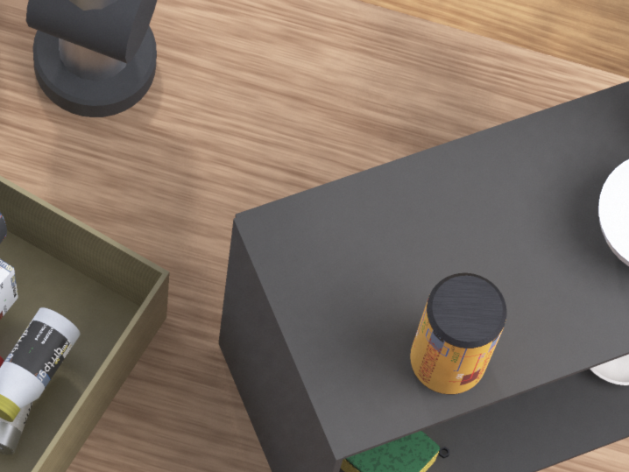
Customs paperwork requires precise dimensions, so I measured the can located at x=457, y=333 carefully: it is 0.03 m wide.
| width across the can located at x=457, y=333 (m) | 0.03 |
